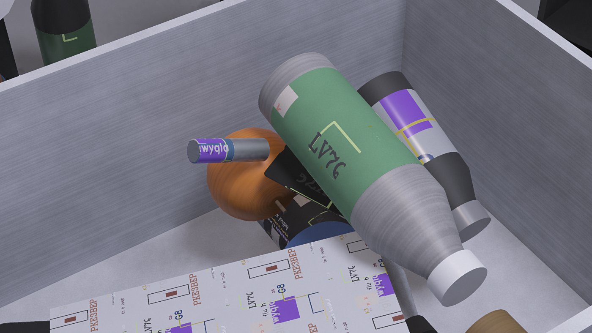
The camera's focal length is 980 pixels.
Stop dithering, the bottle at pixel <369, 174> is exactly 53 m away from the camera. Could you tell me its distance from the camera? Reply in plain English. About 53 cm, going by the photo. Is 53 m a typo?
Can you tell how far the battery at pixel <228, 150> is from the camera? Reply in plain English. It's 57 cm away.
